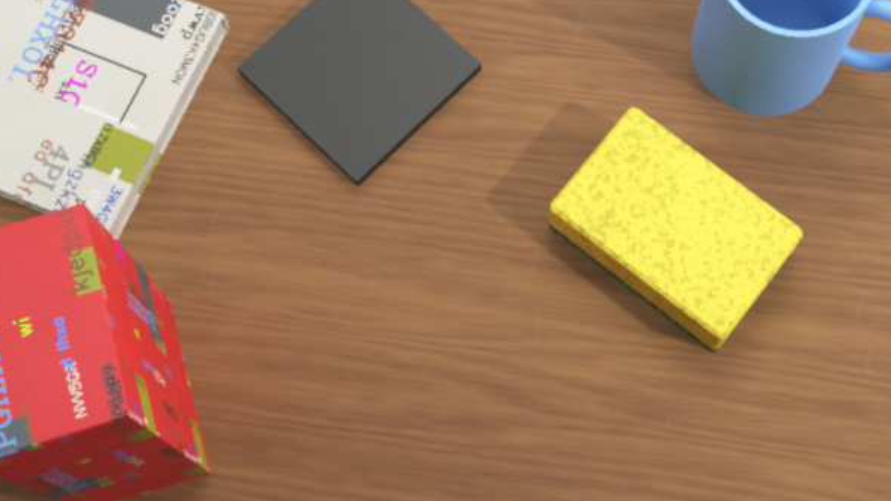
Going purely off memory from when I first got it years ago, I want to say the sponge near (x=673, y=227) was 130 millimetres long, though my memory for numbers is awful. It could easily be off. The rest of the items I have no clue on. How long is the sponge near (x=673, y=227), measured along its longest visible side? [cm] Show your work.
Depth: about 75.3 cm
Edges: (586, 162), (759, 293)
Span in the image = sqrt((759 - 586)^2 + (293 - 162)^2) = 217 px
Focal length: about 1530 px
Real span = depth * span in the image / focal length = 75.3 * 217 / 1530 = 10.7 cm
